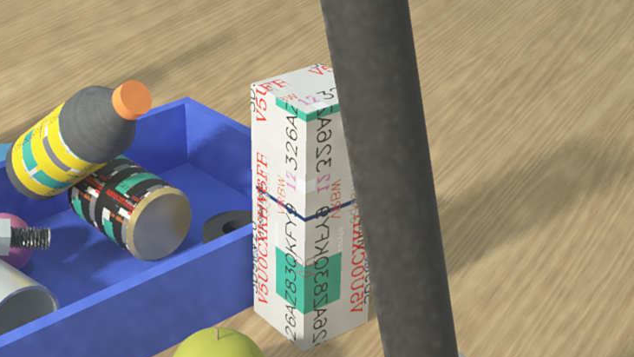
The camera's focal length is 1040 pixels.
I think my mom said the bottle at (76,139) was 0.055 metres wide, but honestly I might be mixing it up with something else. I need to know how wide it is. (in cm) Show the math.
Distance ≈ 90.0 cm
Edges: (59, 106), (100, 167)
Size in pixels = √((100 − 59)² + (167 − 106)²) = 73 px
Actual size = distance × size in pixels / focal length = 90.0 × 73 / 1040 = 6.3 cm
